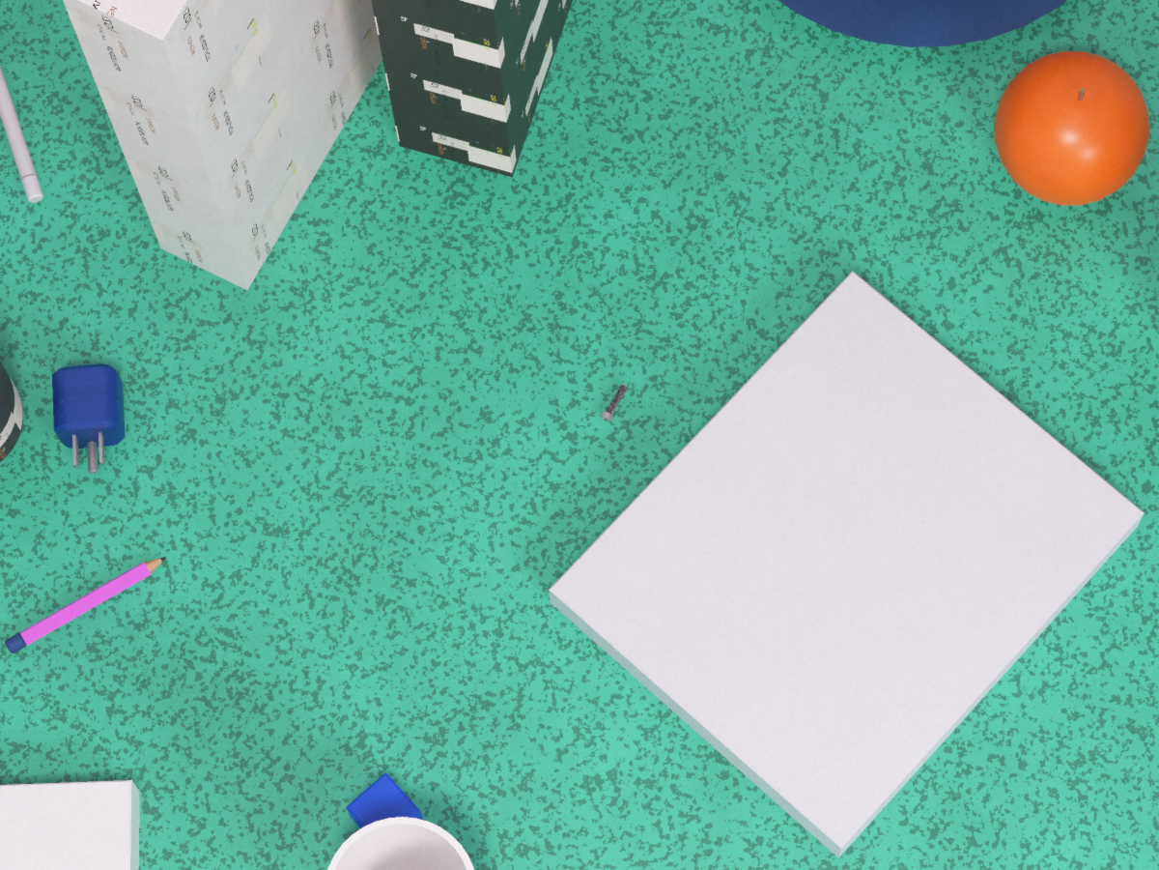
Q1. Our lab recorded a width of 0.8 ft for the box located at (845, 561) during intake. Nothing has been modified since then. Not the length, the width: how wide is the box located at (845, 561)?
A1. It's 0.8 ft.

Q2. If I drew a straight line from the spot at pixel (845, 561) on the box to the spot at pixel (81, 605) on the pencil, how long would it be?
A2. I get 1.3 ft.

